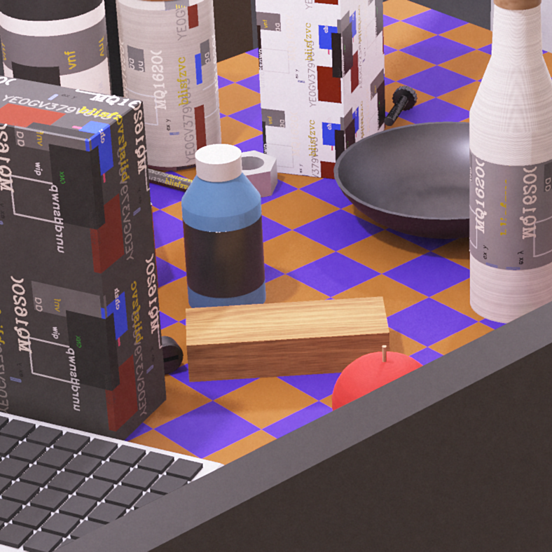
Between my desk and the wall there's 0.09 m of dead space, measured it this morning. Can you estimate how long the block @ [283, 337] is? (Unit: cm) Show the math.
Depth ≈ 137.9 cm
Edges: (186, 345), (389, 332)
Span in the image = sqrt((389 - 186)^2 + (345 - 332)^2) = 203 px
Focal length ≈ 2190 px
True span = depth * span in the image / focal length = 137.9 * 203 / 2190 = 12.8 cm
